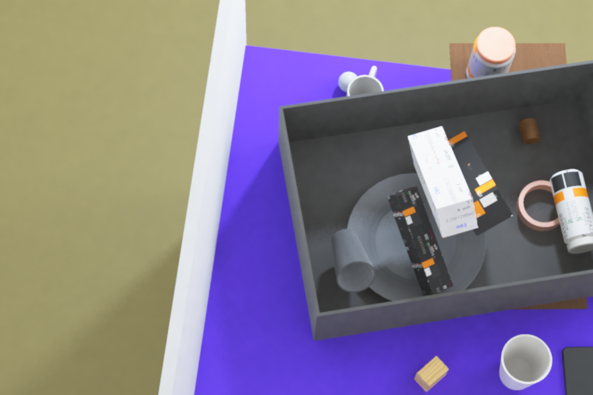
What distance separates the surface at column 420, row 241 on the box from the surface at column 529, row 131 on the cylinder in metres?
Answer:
about 0.33 m
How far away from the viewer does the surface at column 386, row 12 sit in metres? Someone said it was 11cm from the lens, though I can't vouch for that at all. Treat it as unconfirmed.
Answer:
about 3.78 m
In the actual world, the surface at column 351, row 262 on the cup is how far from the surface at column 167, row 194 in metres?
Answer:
about 1.15 m
